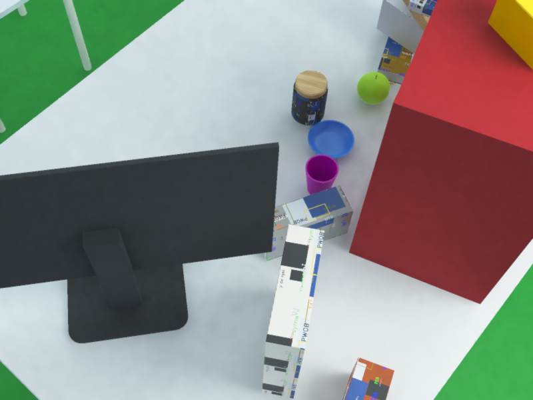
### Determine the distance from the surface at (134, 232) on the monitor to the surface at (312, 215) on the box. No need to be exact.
36 centimetres

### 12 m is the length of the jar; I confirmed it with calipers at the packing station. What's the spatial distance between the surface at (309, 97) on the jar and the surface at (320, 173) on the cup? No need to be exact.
16 centimetres

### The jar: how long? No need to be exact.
That 12 m doesn't fit this picture. I'd estimate 12 centimetres.

